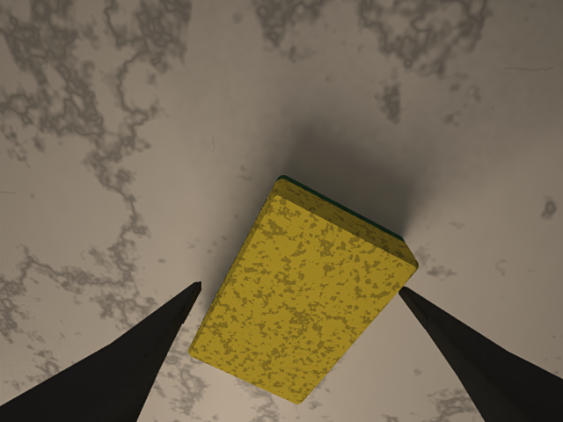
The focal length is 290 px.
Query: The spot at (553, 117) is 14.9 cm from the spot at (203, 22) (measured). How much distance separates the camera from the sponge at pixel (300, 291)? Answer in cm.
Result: 13.1 cm.
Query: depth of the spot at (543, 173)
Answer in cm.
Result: 12.5 cm.
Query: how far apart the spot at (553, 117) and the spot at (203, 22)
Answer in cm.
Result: 14.9 cm.
